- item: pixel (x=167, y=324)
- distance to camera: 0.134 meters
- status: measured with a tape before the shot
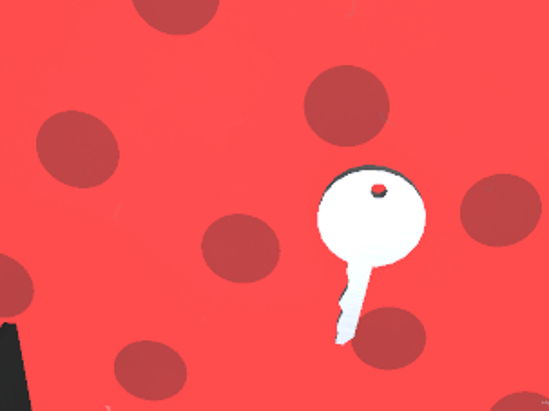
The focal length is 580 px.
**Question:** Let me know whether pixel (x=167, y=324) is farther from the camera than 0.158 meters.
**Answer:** nope

